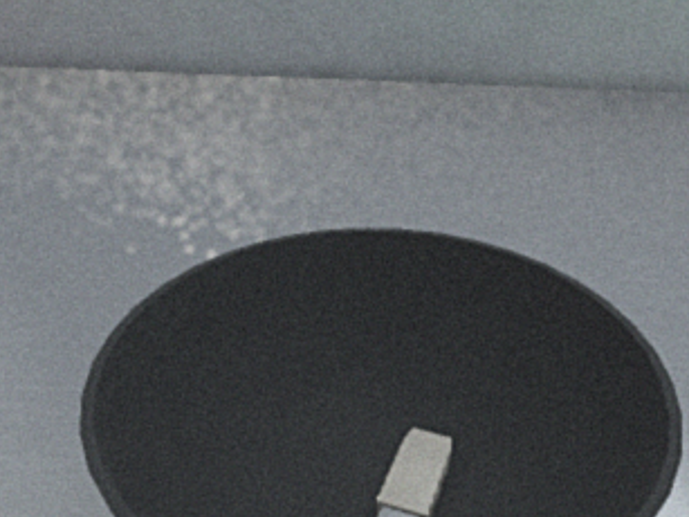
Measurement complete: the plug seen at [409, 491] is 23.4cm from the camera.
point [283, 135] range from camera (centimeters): 61.7
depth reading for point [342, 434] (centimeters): 27.3
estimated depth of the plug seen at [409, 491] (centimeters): 23.4
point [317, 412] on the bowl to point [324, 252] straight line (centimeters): 7.1
